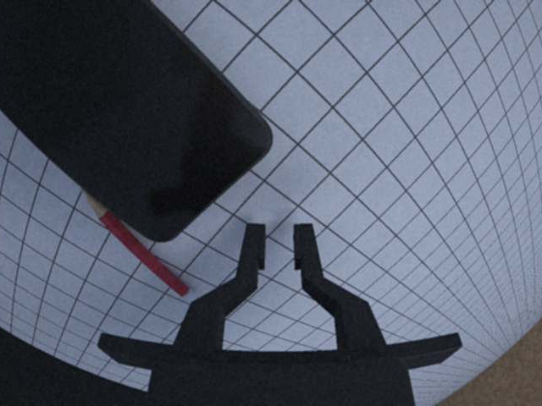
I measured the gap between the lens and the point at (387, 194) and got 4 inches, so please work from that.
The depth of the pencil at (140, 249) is 4 inches.
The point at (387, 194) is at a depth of 4 inches.
